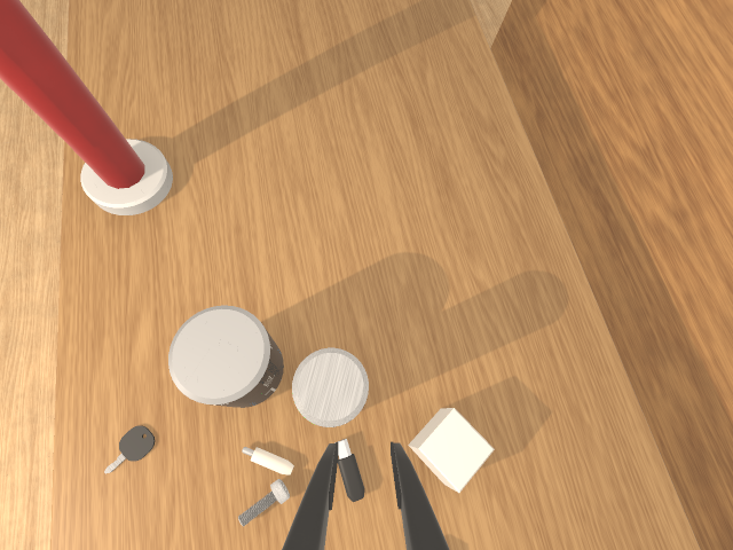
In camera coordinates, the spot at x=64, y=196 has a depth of 437 millimetres.
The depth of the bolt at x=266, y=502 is 345 millimetres.
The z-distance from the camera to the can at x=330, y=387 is 267 millimetres.
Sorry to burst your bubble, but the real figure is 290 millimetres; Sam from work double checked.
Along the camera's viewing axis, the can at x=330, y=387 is 290 millimetres out.
